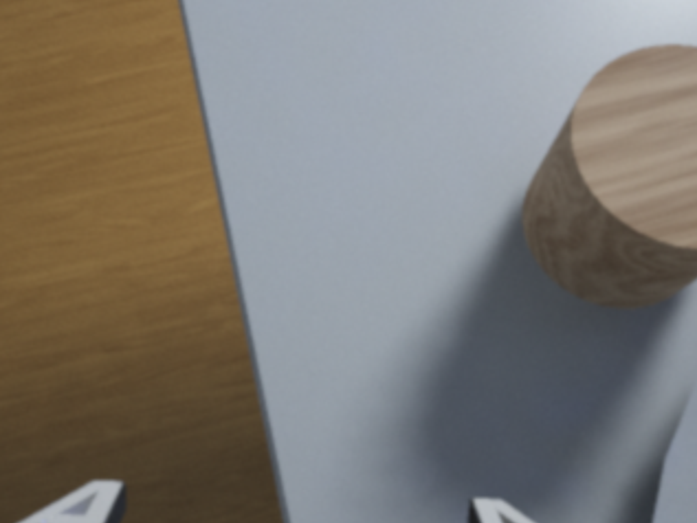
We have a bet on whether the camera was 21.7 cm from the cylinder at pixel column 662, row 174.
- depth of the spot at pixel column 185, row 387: 85.4 cm.
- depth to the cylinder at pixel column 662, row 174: 18.2 cm.
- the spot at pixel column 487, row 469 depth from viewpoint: 20.8 cm.
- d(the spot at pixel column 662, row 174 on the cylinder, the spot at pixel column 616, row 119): 1.8 cm.
